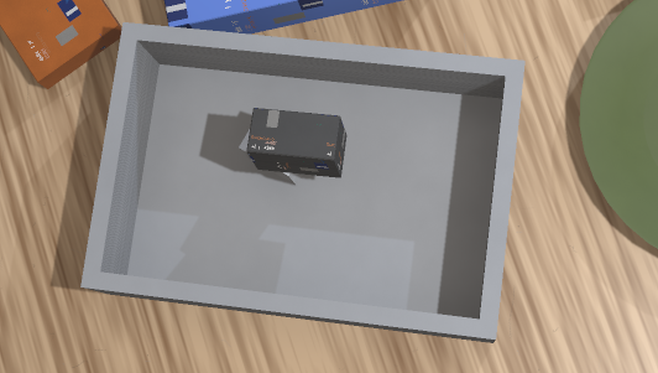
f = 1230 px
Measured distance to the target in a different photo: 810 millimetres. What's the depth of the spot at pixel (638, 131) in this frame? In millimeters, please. 940
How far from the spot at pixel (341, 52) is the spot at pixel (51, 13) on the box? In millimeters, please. 249
